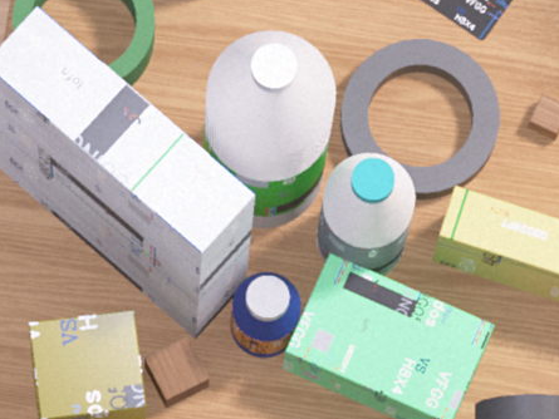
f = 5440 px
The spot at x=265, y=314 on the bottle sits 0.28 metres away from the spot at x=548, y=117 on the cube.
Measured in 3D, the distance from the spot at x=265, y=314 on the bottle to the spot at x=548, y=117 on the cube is 0.28 metres.
